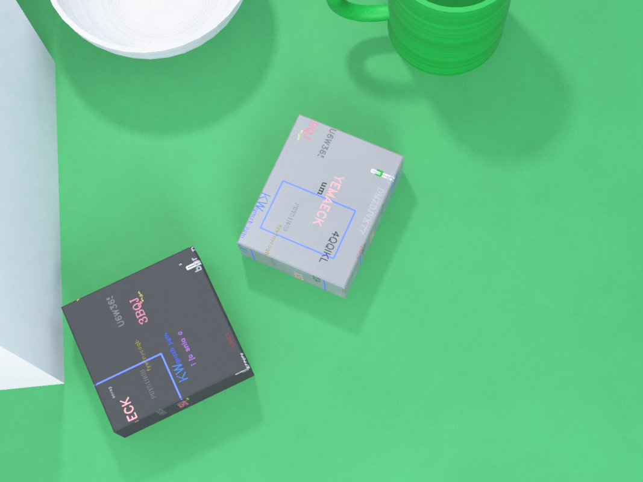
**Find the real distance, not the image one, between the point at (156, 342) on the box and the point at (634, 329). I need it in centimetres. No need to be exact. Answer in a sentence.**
A straight line from the point at (156, 342) on the box to the point at (634, 329) would be 27 cm long.

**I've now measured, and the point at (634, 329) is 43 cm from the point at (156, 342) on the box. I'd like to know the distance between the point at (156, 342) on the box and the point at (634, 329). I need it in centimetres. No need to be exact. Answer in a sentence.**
The Euclidean distance from the point at (156, 342) on the box to the point at (634, 329) measures 43 cm.

